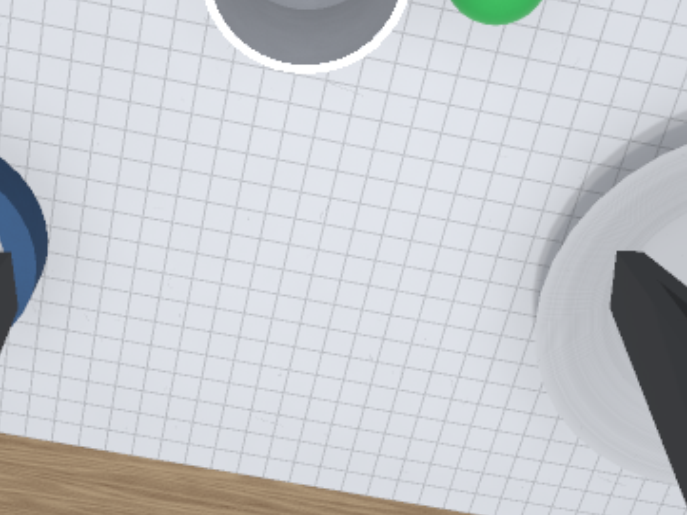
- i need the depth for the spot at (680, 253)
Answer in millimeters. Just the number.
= 512
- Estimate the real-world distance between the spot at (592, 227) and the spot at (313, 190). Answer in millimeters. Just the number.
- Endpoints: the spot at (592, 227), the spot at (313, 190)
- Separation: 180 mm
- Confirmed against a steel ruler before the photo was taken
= 180
